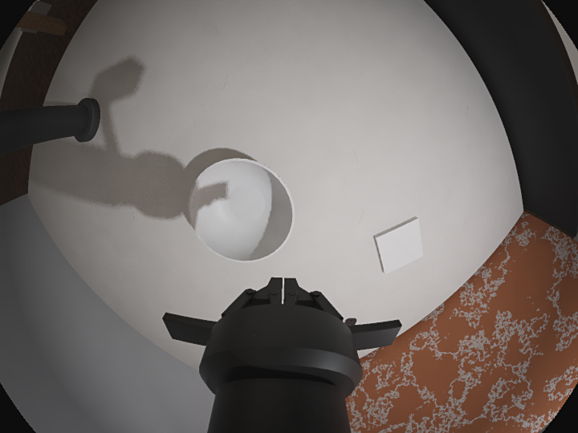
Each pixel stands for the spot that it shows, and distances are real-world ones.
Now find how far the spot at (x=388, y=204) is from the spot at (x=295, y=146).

16.8 centimetres

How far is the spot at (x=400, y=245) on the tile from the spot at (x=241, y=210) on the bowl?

27 centimetres

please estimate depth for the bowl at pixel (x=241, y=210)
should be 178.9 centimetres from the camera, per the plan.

30.4 centimetres

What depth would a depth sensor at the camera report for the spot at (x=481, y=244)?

33 centimetres

